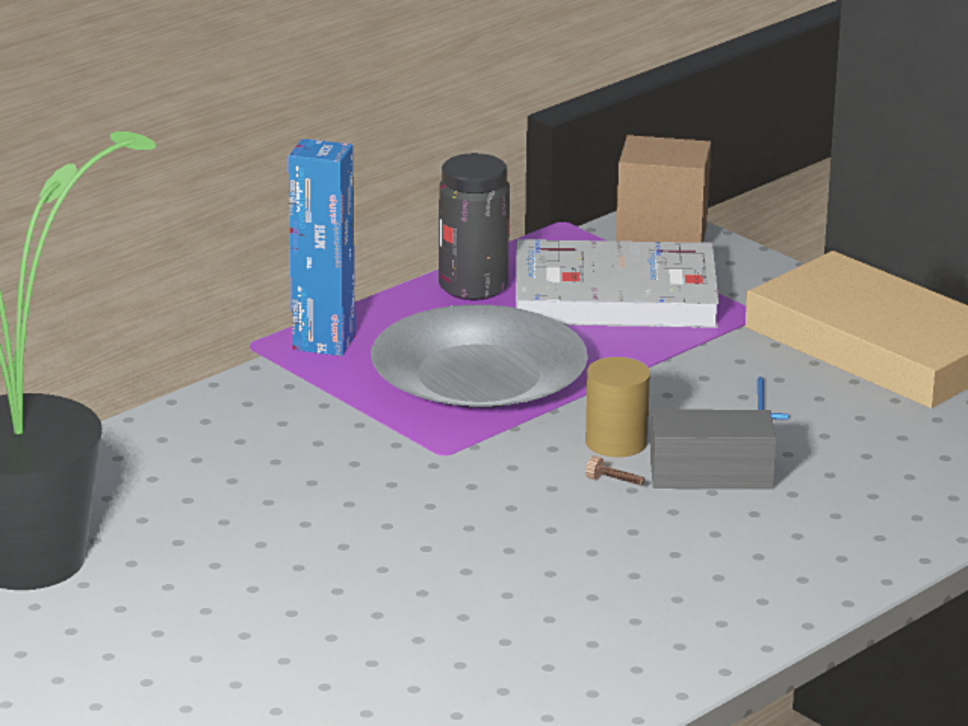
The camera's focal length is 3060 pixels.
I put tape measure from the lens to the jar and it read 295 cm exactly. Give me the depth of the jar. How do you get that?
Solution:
Distance from the camera = 295.0 cm (from the question)
So the depth is 295.0 cm.
